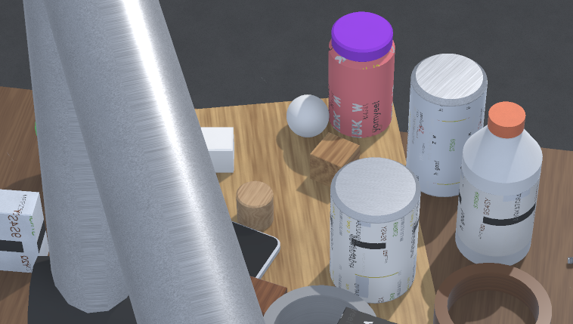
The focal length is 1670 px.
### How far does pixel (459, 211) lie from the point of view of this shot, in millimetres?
Depth: 1439 mm.

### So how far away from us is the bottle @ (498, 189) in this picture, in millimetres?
Roughly 1383 mm.

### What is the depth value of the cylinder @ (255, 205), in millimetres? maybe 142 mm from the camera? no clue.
Maybe 1463 mm.

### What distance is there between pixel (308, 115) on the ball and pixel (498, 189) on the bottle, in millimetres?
Around 230 mm, point to point.

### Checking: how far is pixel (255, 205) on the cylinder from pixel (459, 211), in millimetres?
Somewhere around 178 mm.

